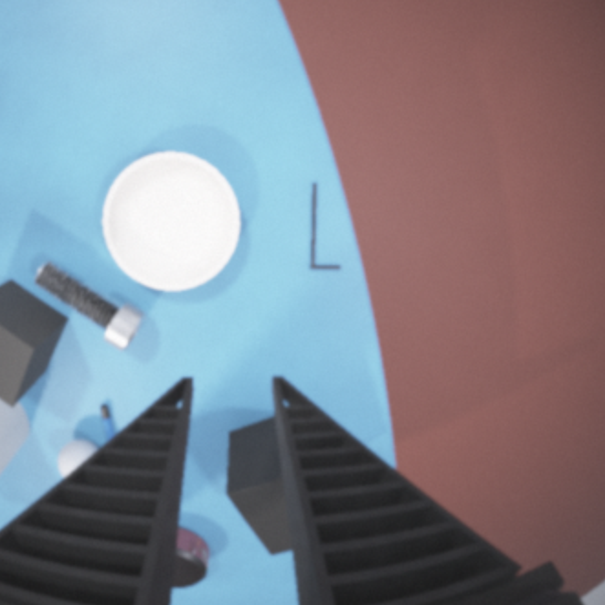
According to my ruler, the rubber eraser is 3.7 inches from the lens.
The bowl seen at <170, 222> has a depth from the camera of 8.8 inches.
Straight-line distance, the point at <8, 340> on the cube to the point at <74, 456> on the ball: 4.5 inches.
